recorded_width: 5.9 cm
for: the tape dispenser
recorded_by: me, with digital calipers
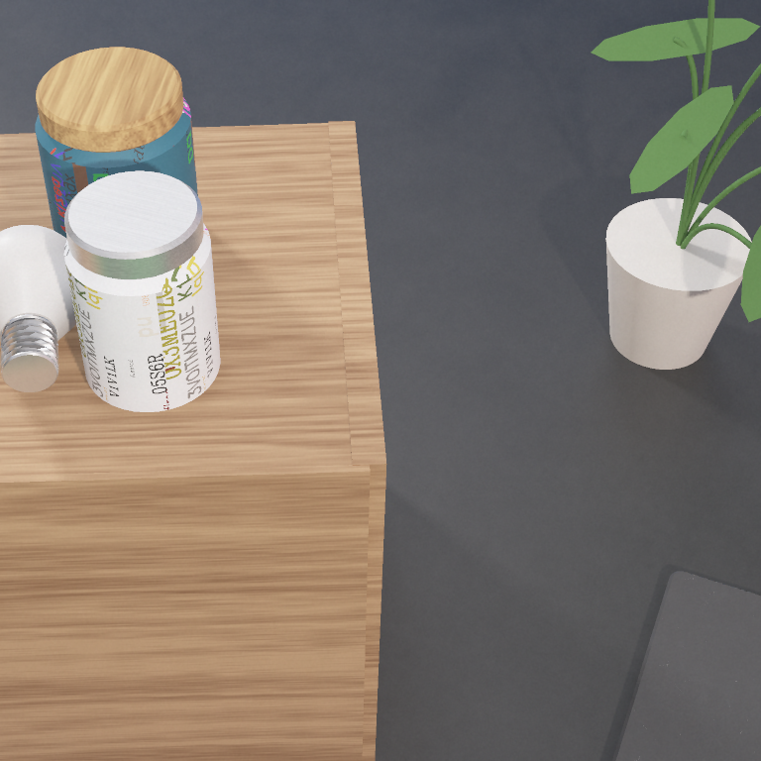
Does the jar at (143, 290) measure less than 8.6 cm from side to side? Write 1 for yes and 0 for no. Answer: 1
